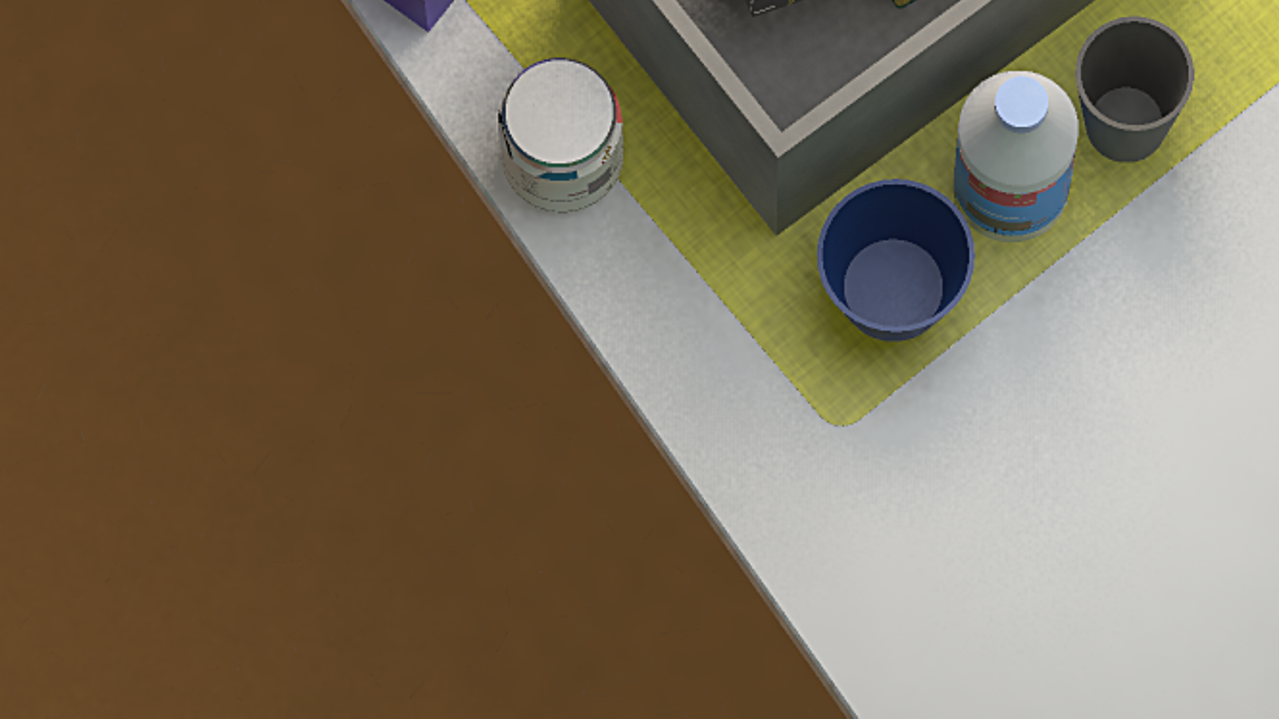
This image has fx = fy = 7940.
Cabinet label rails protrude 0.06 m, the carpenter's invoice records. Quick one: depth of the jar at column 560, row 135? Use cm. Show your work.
True size: about 7.1 cm
Endpoints: (499, 135), (622, 135)
Apparent size = 622 - 499 = 123 px
Depth = focal length * true size / apparent size = 7940 * 7.1 / 123 = 458.3 cm
